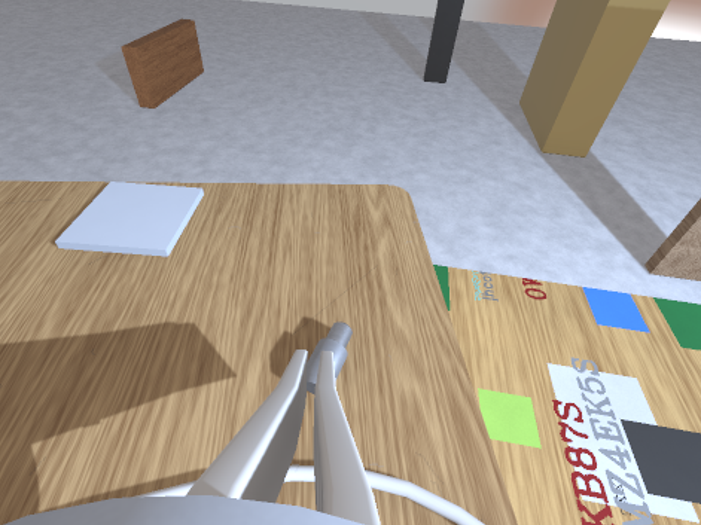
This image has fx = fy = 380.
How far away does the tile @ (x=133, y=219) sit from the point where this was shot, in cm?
24.5 cm.
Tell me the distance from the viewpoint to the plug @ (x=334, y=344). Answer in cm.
17.5 cm.
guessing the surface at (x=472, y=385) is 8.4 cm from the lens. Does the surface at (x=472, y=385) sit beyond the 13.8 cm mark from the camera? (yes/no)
Yes.
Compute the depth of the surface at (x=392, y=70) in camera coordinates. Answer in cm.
249.5 cm.
